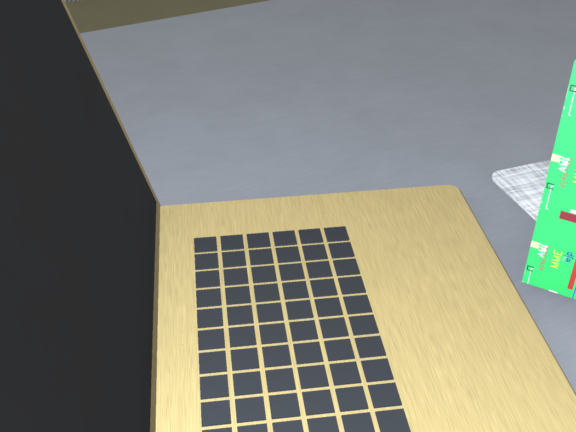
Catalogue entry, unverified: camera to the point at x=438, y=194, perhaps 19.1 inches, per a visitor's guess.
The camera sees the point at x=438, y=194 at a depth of 23 inches.
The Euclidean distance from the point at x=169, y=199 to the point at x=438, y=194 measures 8.5 inches.
